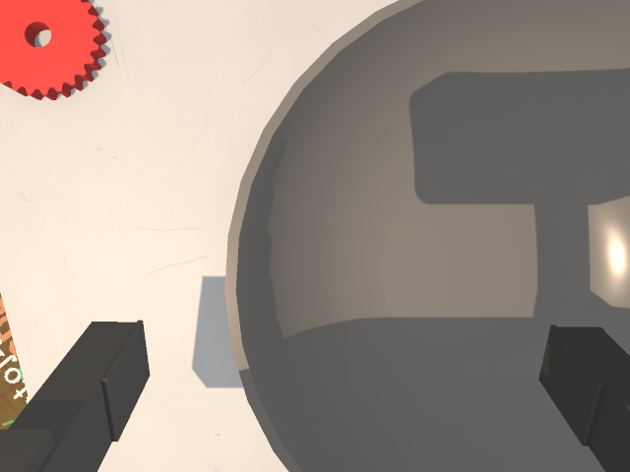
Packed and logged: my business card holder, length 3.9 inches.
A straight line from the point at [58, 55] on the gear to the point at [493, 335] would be 8 inches long.
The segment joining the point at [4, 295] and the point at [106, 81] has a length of 4 inches.
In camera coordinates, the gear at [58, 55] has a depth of 7 inches.
